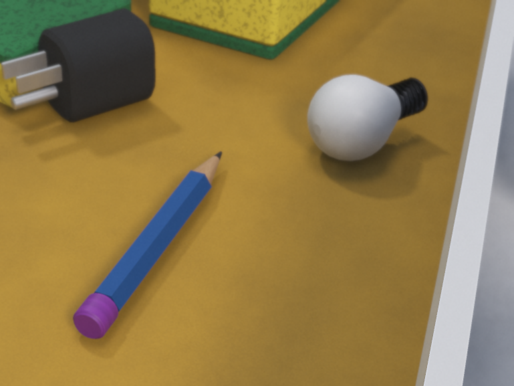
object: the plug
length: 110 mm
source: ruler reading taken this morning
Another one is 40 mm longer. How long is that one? 150 mm
